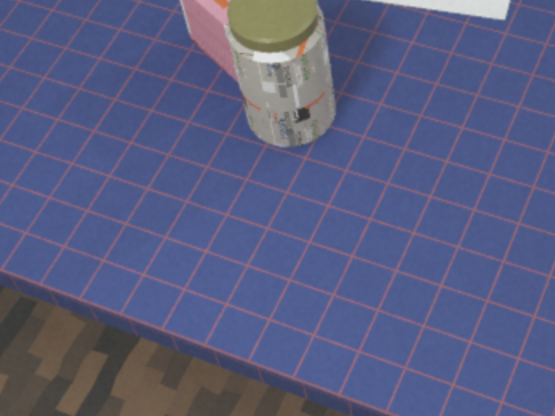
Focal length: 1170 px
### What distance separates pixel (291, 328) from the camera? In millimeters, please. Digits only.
828

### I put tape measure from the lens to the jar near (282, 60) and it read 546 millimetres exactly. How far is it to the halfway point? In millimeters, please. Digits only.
273

